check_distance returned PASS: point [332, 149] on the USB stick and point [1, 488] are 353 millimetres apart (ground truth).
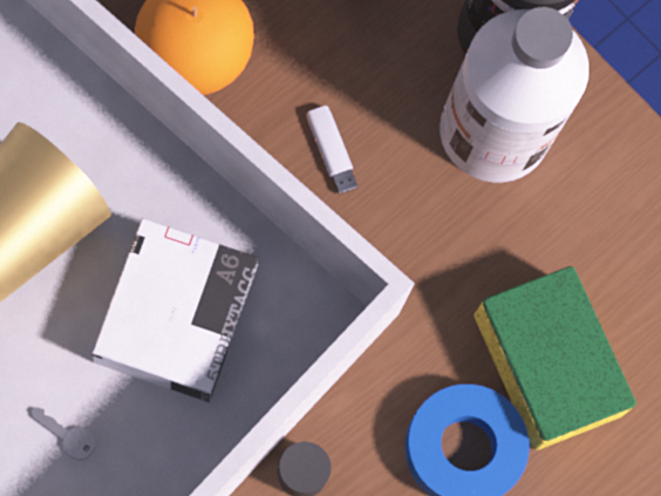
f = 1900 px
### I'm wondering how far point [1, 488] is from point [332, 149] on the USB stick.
353 millimetres

